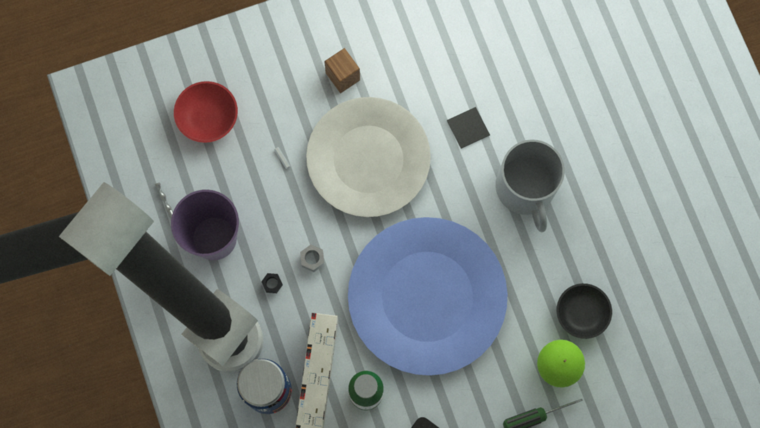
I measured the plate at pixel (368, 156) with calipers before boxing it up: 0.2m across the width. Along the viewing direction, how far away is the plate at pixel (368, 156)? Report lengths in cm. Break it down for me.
Real span ≈ 20.0 cm, as given
Opposite edges: (306, 156), (430, 156)
Span in pixels = 430 - 306 = 124 px
Focal length ≈ 1260 px
Distance = focal length * real span / span in pixels = 1260 * 20.0 / 124 = 203.2 cm
